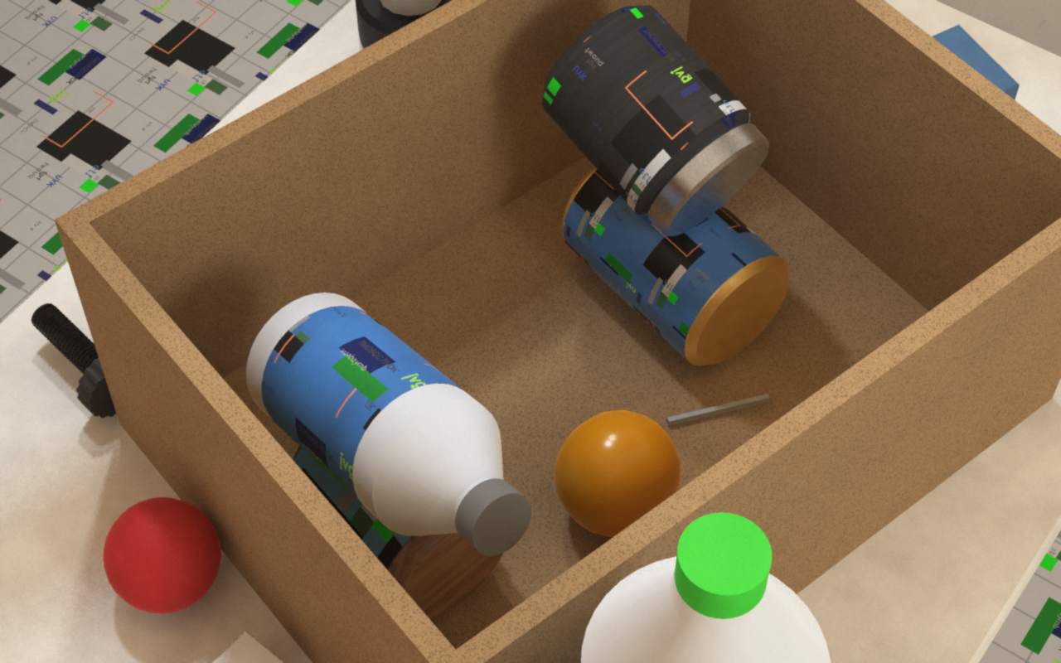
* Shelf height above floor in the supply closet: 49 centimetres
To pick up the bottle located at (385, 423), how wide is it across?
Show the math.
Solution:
Distance ≈ 81.6 cm
Endpoints: (342, 486), (444, 375)
Span in the image = √((444 - 342)² + (486 - 375)²) = 151 px
Focal length ≈ 1870 px
Actual span = distance × span in the image / focal length = 81.6 × 151 / 1870 = 6.6 cm
